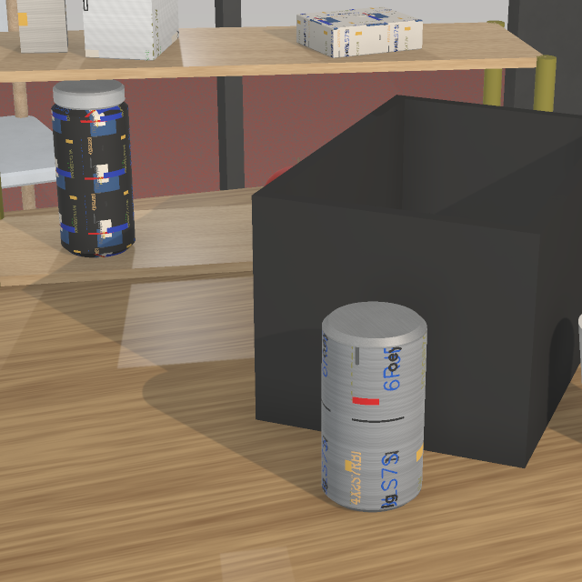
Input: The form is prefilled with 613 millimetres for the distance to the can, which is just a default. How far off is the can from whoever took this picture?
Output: The distance between the lens and the can is 853 millimetres.
